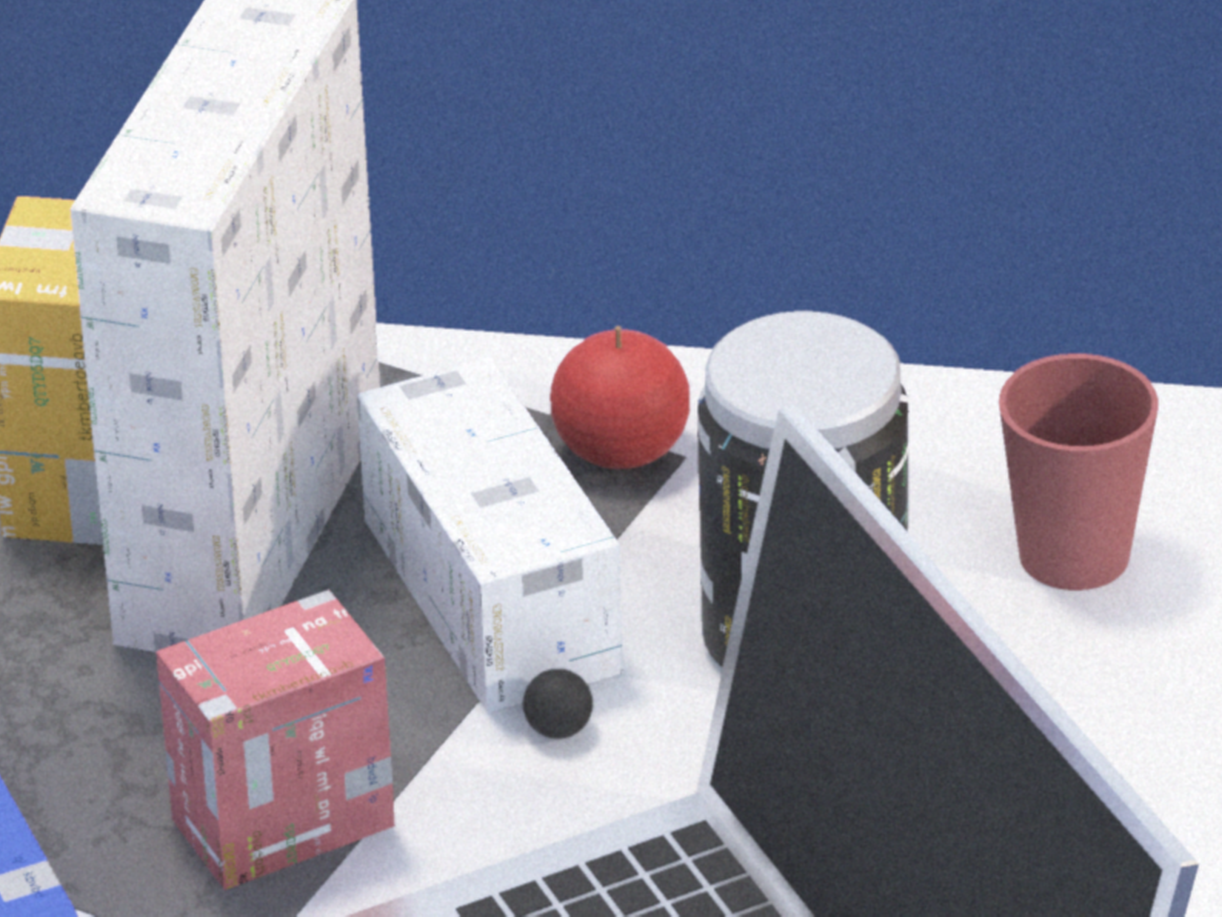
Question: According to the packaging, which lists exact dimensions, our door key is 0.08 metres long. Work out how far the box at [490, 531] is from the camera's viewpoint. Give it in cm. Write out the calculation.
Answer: Real size ≈ 15.7 cm
Opposite edges: (397, 384), (587, 682)
Size in pixels = √((587 − 397)² + (682 − 384)²) = 353 px
Focal length ≈ 5820 px
Distance from the camera = focal length × real size / size in pixels = 5820 × 15.7 / 353 = 258.8 cm
